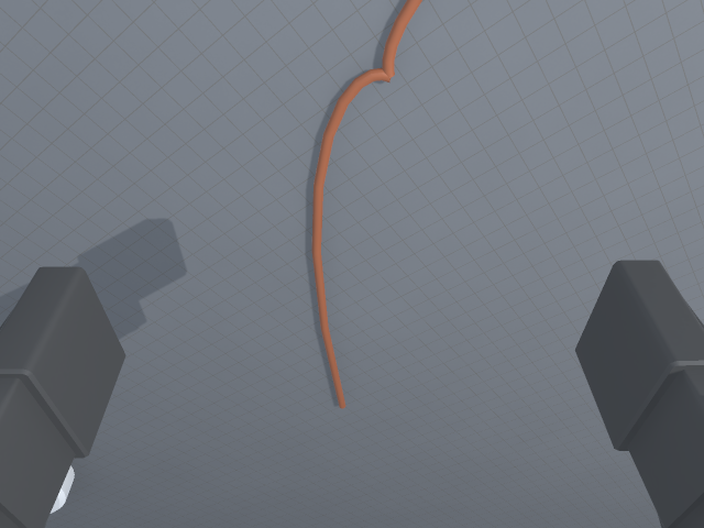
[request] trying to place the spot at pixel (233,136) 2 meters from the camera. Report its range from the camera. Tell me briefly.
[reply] Estimated at 0.203 meters.
